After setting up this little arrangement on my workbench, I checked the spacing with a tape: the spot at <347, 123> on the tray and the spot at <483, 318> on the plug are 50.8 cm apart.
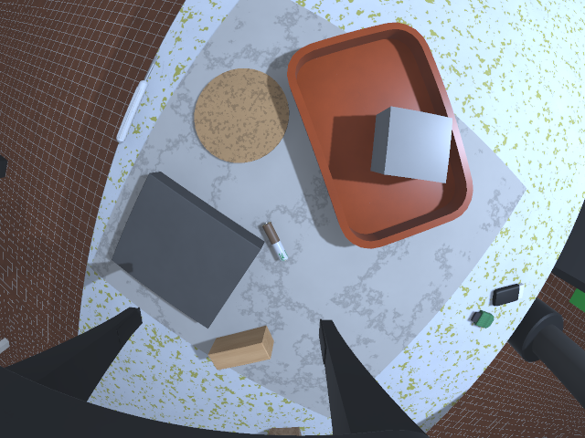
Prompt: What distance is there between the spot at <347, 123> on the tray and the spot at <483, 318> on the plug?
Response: 50.8 cm

